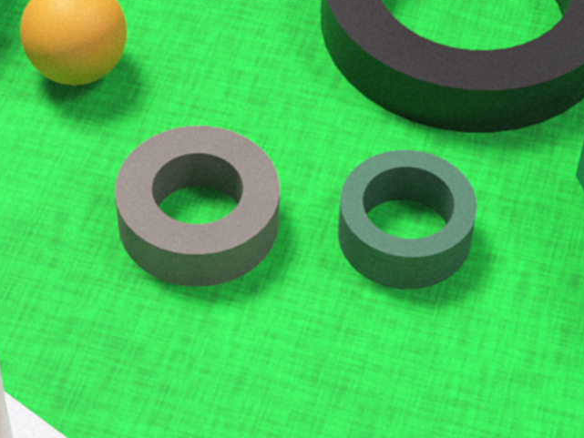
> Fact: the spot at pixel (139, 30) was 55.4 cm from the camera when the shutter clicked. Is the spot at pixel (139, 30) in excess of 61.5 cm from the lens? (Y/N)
N
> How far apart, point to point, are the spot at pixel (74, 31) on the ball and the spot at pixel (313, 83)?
7.8 cm
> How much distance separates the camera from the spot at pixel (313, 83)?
54.2 cm
